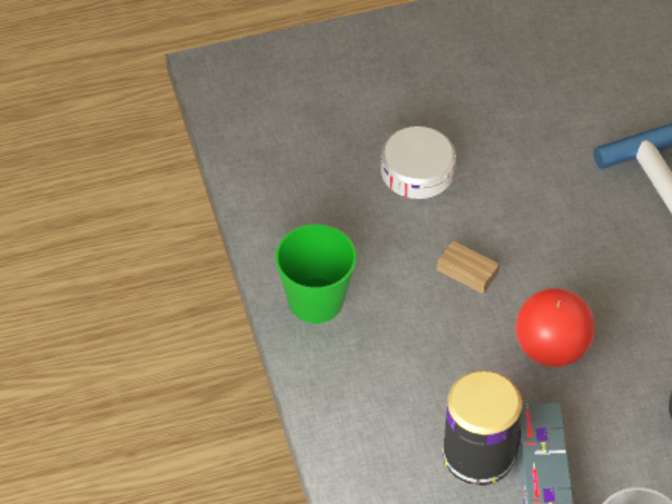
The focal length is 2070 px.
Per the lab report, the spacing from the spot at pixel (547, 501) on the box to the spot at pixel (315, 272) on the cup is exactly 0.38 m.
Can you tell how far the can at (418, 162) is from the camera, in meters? 2.33 m.
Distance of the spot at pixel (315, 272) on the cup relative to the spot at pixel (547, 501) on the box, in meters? 0.38 m.
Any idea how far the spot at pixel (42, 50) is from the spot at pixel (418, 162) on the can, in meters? 1.15 m.
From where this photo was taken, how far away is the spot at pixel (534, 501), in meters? 2.07 m.
